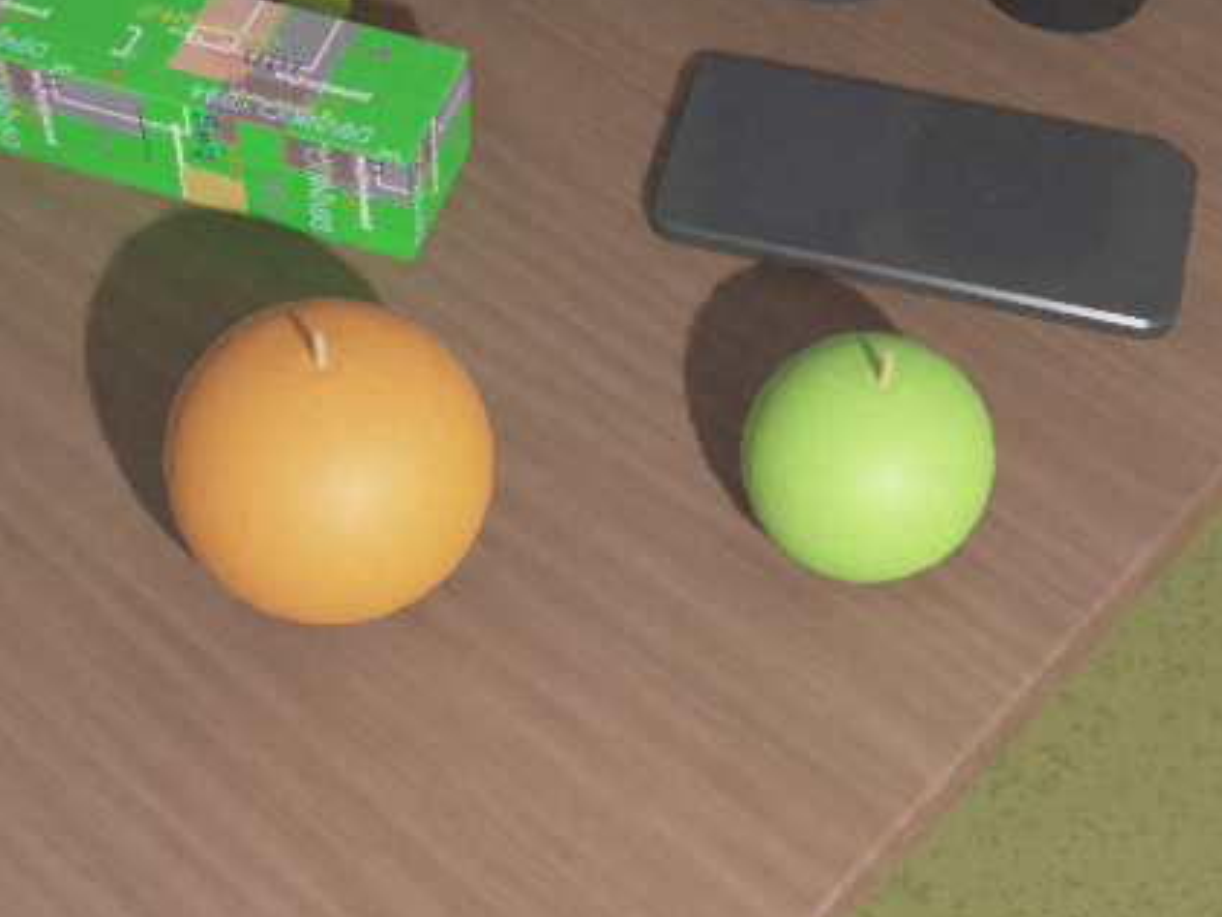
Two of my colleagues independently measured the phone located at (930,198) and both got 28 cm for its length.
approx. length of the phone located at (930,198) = 28 cm
